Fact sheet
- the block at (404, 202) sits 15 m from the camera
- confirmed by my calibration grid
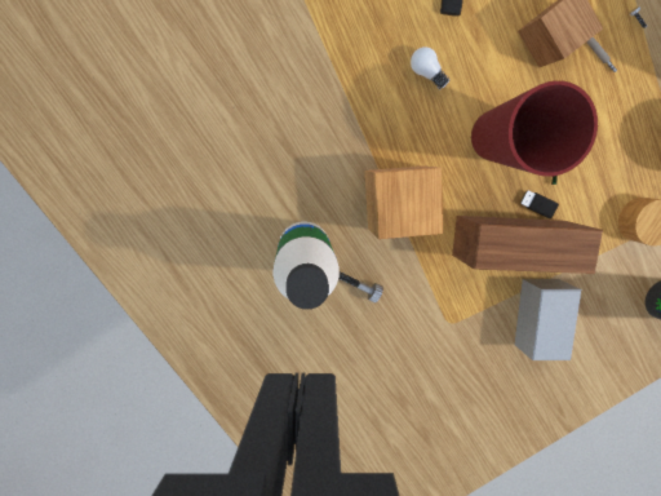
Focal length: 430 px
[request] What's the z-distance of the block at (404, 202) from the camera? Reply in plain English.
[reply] 15 m can't be right. It looks like about 14.6 inches.
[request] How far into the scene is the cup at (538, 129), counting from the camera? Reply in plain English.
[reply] About 15.4 inches from the camera.
